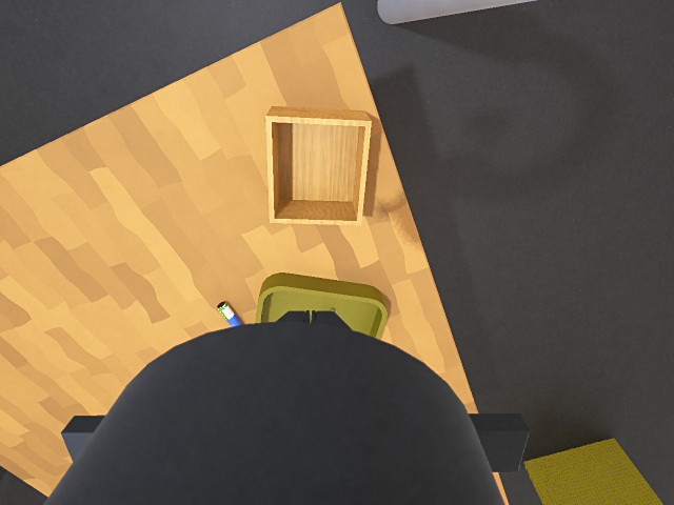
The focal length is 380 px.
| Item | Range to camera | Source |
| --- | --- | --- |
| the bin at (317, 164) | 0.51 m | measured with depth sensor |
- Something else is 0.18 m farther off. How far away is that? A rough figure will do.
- 0.69 m.
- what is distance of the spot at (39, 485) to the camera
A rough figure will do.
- 0.85 m.
